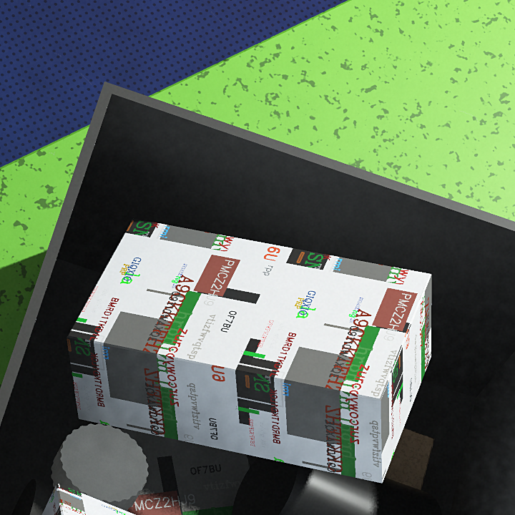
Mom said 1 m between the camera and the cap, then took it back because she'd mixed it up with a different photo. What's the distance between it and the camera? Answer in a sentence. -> It's about 1.24 m away.
